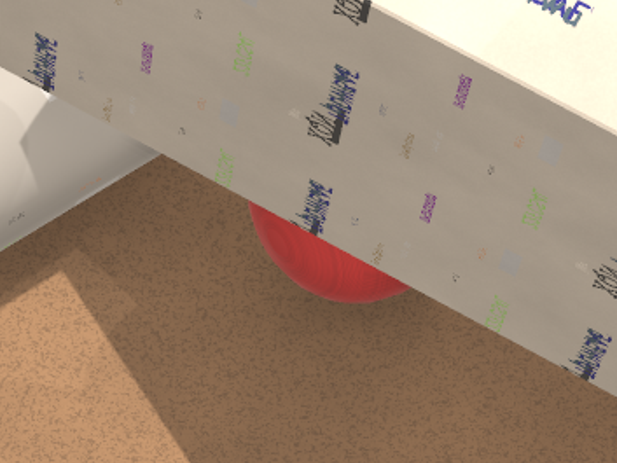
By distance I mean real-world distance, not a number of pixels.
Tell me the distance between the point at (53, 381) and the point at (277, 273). ~7.5 cm
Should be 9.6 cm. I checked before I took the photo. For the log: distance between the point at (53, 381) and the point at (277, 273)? It comes to 9.6 cm.
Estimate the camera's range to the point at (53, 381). The depth is 165.5 cm.
